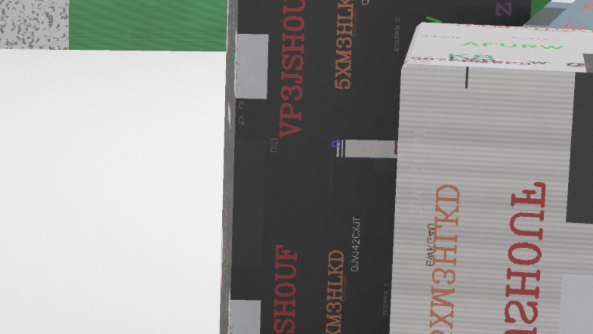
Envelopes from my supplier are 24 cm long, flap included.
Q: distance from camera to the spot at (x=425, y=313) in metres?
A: 0.267 m
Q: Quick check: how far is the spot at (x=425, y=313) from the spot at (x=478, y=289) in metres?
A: 0.008 m
